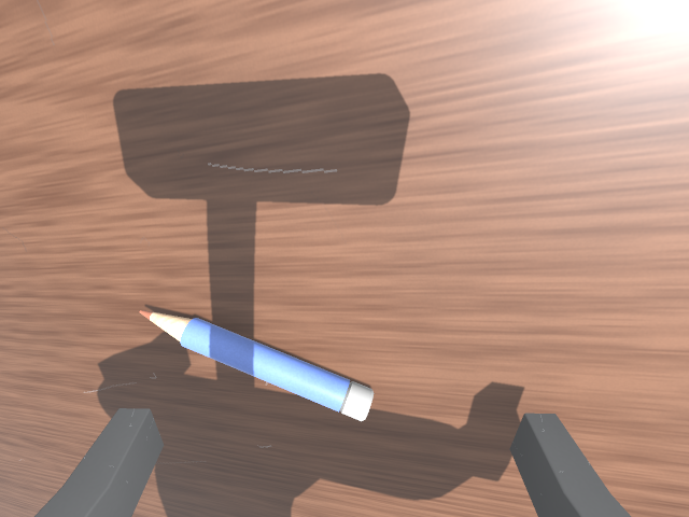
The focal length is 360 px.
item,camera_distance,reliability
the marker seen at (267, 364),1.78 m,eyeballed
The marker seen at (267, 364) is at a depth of 0.13 m.
